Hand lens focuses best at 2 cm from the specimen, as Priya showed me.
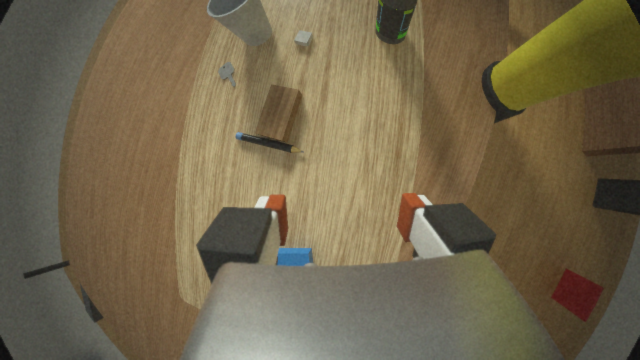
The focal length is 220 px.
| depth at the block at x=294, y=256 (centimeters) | 28 |
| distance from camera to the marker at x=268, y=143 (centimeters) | 29.4 |
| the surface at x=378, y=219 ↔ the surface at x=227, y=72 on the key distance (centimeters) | 32.4 |
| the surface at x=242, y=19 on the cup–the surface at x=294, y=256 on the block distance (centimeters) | 32.5 |
